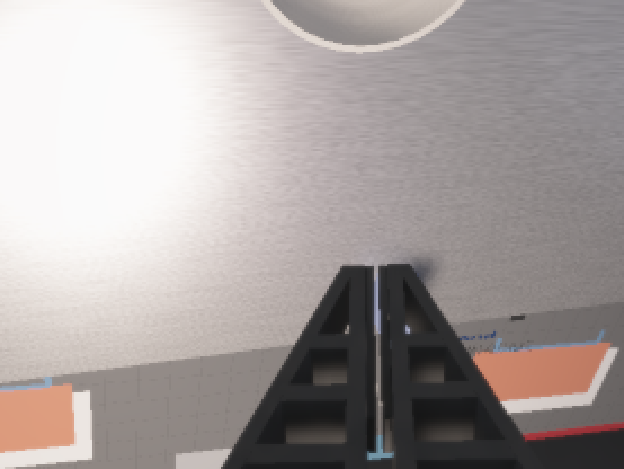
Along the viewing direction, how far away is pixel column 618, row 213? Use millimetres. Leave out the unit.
404
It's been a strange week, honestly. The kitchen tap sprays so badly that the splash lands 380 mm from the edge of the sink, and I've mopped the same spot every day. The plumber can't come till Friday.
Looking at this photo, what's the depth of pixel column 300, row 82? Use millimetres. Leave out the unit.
312
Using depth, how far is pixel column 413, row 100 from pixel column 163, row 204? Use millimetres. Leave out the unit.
130
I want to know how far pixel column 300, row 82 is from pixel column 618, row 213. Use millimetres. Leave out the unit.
218
